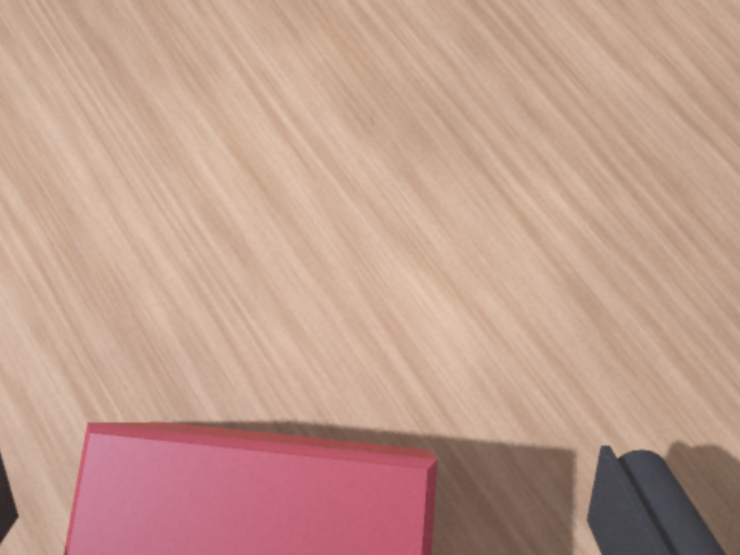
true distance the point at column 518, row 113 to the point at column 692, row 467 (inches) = 3.1
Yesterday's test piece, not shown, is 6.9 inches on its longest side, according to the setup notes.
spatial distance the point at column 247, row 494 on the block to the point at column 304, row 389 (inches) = 1.5
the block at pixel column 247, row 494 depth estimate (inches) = 3.6
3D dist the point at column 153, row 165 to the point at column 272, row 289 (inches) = 1.6
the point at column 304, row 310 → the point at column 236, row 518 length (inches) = 1.9
